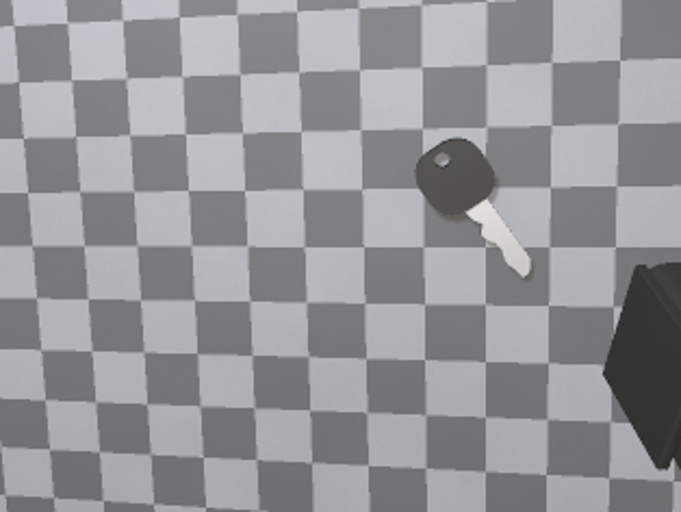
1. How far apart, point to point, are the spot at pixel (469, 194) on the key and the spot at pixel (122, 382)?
Looks like 11.5 centimeters.
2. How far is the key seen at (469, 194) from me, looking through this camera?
25.2 centimeters.
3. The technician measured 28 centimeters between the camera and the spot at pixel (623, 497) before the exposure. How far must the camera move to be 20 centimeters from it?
That comes to 8 centimeters.
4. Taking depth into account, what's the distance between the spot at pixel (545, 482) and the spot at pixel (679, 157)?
Straight line: 9.7 centimeters.
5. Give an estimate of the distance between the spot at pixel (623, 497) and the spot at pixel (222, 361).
I get 11.7 centimeters.
